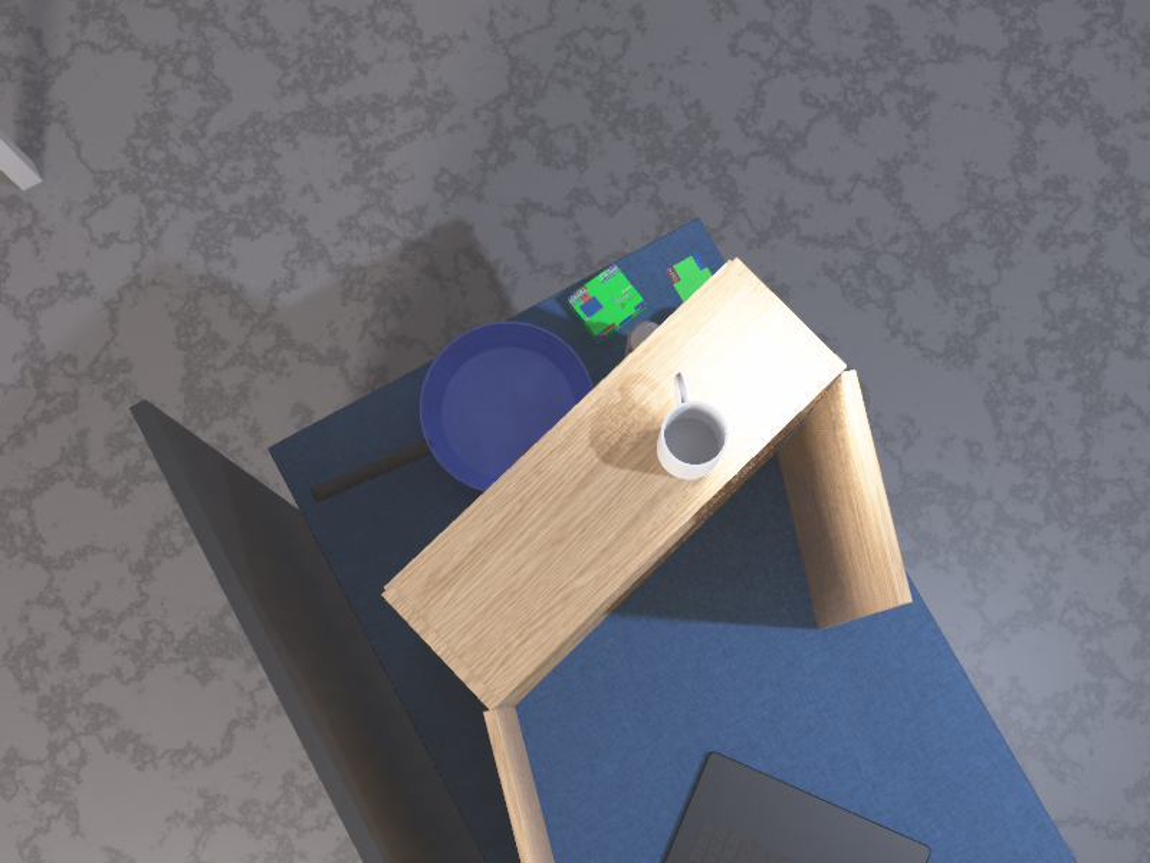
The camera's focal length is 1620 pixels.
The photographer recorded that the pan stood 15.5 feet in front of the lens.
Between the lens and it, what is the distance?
15.5 feet
